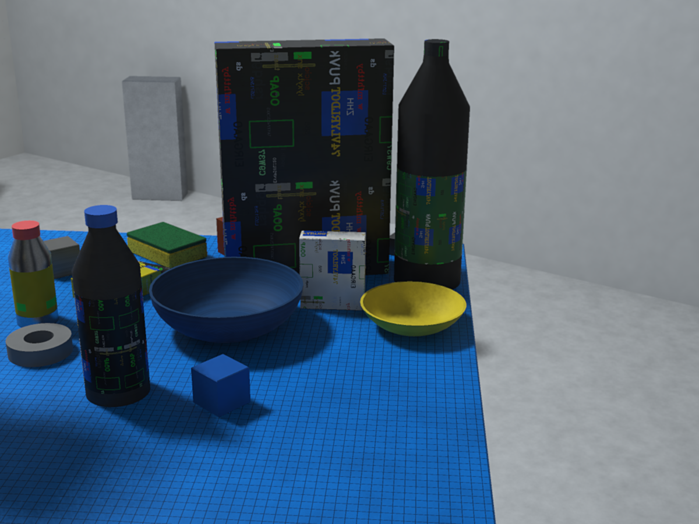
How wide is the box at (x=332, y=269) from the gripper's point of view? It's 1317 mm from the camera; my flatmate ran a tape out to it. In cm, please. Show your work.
Depth = 131.7 cm, as given
Edge pixels: (300, 269), (364, 271)
Apparent span = sqrt((364 - 300)^2 + (271 - 269)^2) = 64 px
Focal length: about 930 px
Physical span = depth * apparent span / focal length = 131.7 * 64 / 930 = 9.1 cm
